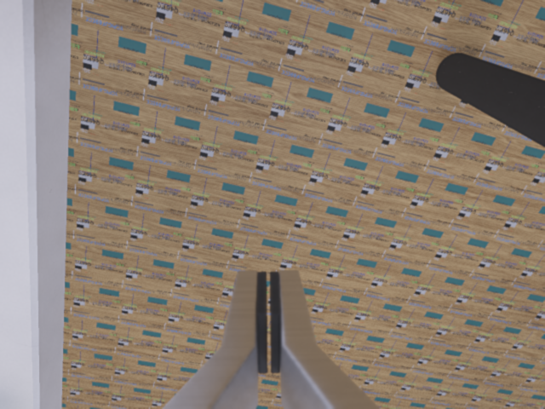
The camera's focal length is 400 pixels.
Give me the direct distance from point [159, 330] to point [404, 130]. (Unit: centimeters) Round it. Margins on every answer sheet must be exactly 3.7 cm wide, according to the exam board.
approx 99 cm

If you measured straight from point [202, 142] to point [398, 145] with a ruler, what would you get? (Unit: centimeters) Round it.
51 cm

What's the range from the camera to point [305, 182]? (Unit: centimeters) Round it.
Roughly 109 cm from the viewpoint.

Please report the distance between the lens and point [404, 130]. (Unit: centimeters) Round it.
103 cm.

